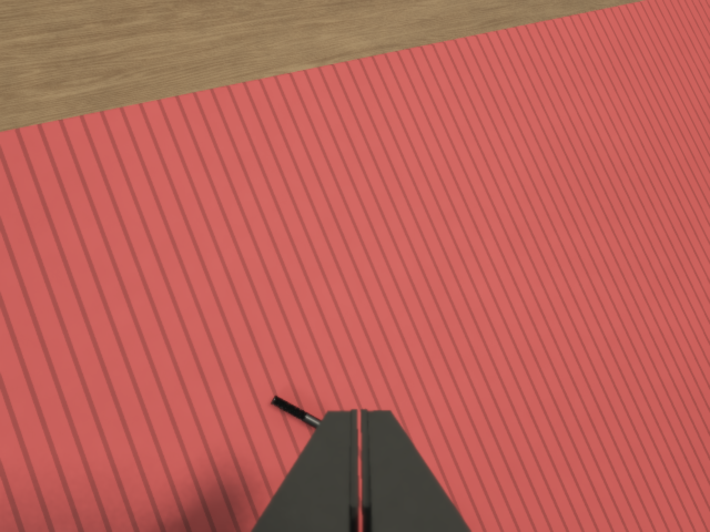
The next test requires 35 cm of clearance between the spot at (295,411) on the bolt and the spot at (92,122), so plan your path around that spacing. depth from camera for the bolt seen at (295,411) approx. 19 cm
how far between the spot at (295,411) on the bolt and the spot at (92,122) approx. 18 cm
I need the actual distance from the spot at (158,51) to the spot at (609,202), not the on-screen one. approx. 101 cm
